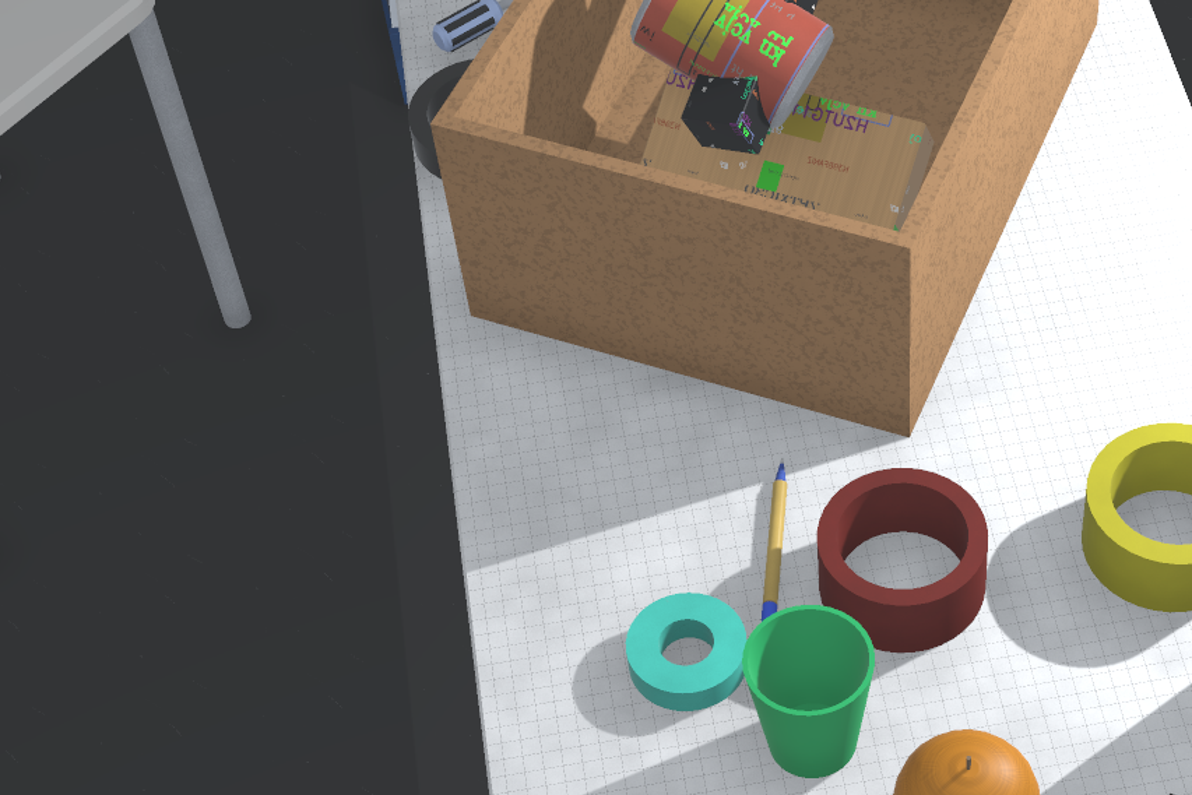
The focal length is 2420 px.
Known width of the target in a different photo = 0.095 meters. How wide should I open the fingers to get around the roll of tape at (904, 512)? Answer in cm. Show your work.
Distance from the camera ≈ 138.2 cm
Edges: (818, 560), (985, 560)
Apparent size = 985 - 818 = 167 px
Physical size = distance from the camera · apparent size / focal length = 138.2 · 167 / 2420 = 9.5 cm
